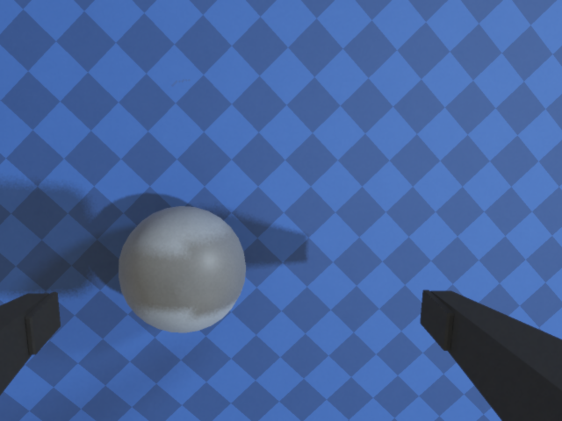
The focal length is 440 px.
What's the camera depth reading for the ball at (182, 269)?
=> 13 cm
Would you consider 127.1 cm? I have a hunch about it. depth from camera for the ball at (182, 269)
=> 13 cm
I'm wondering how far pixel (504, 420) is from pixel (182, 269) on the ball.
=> 8.7 cm
